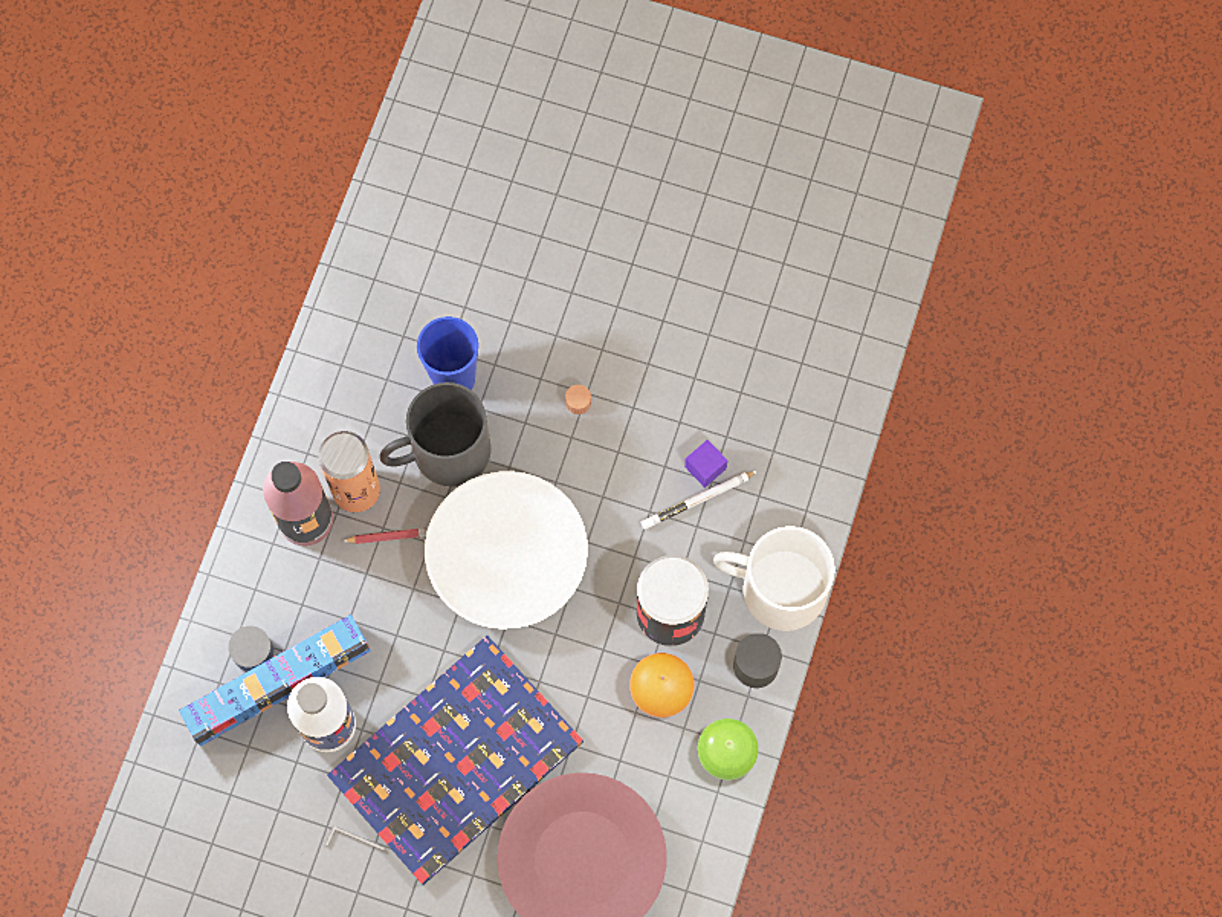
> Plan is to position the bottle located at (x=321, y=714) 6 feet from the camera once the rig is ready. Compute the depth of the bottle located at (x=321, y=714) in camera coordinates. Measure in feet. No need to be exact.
8 feet
